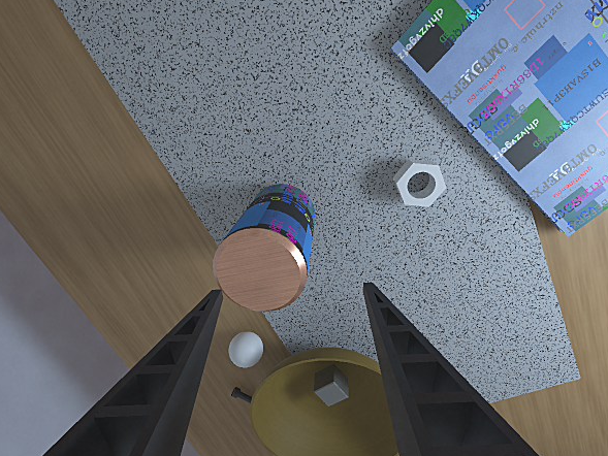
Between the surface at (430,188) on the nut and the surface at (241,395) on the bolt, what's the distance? 35 cm
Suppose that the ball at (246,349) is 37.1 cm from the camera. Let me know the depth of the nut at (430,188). 30.5 cm
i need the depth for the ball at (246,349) 37.1 cm
